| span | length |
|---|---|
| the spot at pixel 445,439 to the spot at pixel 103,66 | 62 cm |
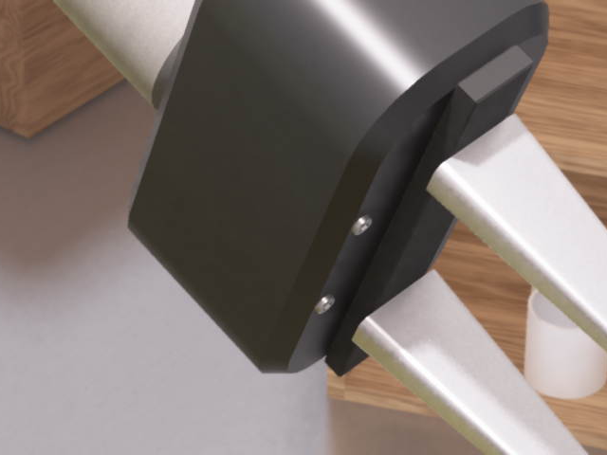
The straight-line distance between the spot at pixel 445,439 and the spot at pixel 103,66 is 62 cm.
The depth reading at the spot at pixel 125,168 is 273 cm.
